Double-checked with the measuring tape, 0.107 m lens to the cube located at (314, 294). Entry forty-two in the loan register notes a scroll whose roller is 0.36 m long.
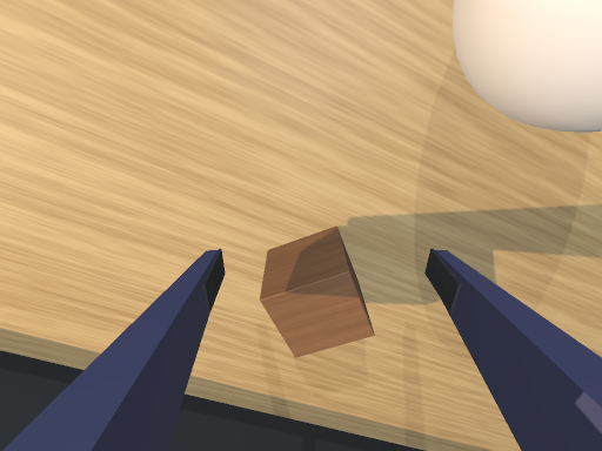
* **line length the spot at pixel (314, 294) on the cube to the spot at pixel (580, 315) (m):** 0.17
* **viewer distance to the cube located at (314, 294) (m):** 0.107
